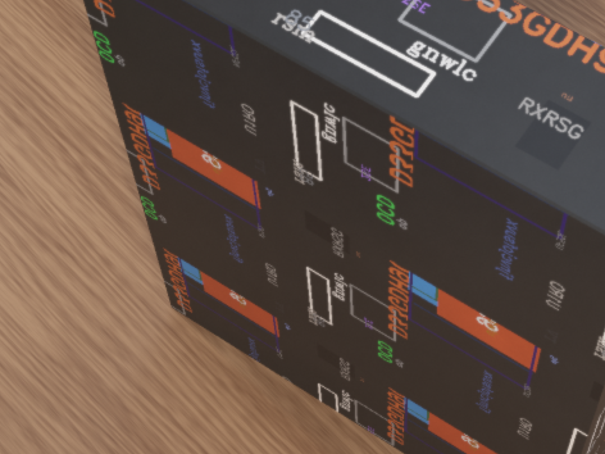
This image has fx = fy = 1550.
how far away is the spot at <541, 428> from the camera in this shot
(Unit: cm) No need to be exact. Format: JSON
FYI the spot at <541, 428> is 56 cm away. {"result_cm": 56}
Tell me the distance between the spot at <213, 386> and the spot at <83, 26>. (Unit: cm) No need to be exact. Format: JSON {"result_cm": 21}
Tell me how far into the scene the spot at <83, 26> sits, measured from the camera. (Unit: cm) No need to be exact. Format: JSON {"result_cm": 80}
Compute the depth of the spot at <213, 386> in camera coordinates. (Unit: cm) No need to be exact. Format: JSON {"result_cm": 70}
